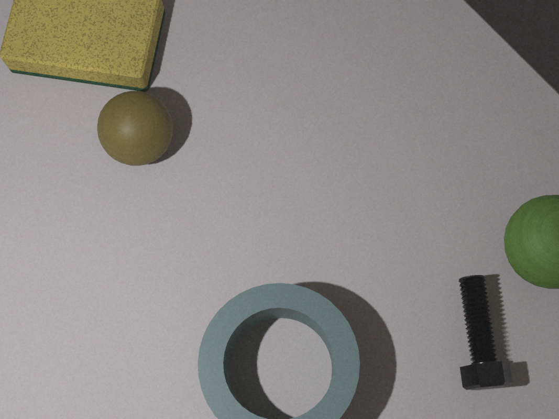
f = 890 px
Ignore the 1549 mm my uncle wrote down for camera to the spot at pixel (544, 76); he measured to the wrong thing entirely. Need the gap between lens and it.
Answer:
1358 mm
